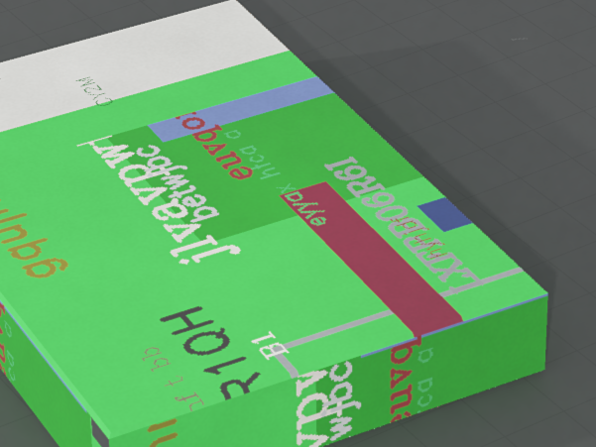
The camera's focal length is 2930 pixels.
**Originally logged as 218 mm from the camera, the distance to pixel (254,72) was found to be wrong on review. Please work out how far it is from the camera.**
660 mm

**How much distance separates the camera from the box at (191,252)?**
601 mm

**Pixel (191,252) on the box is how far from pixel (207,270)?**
7 mm

